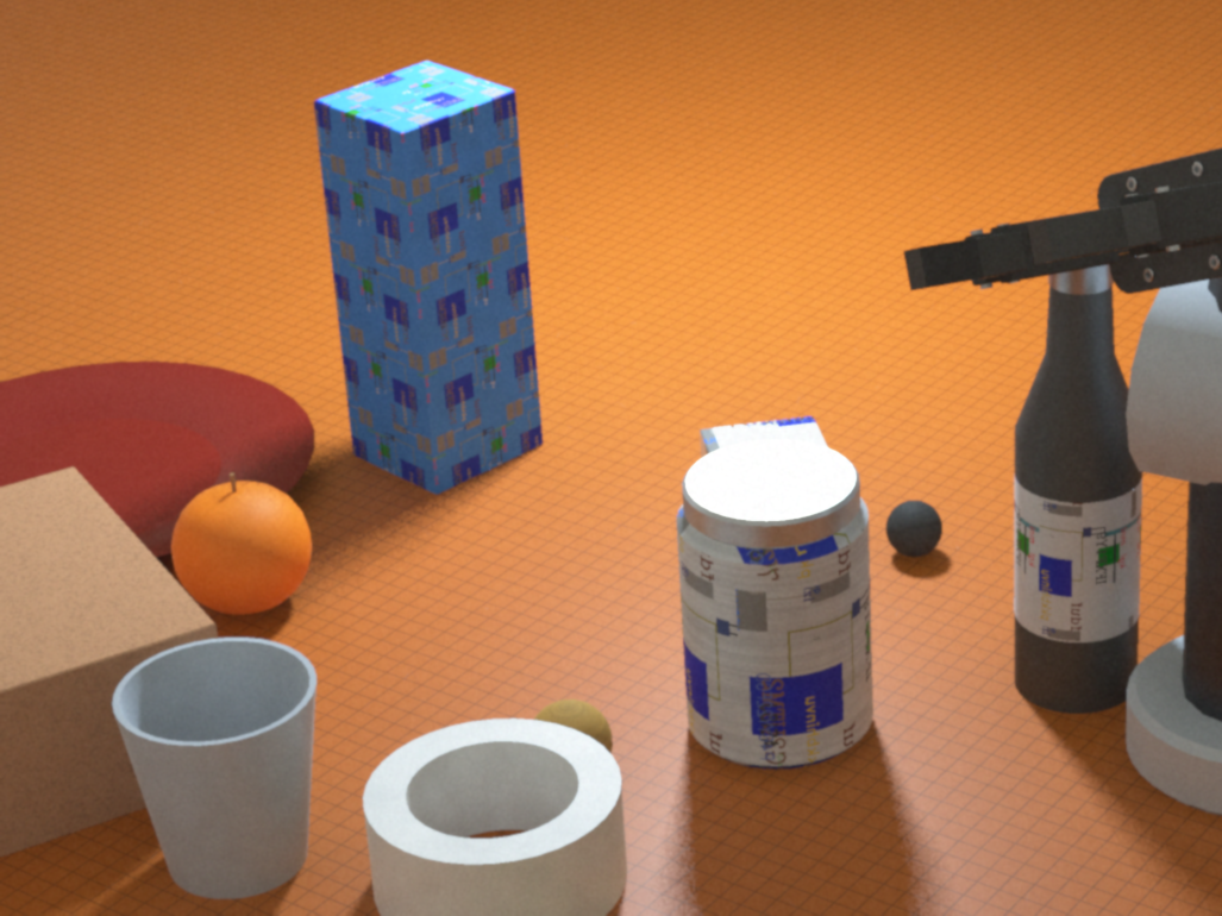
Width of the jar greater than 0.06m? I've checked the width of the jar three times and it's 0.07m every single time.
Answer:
Yes
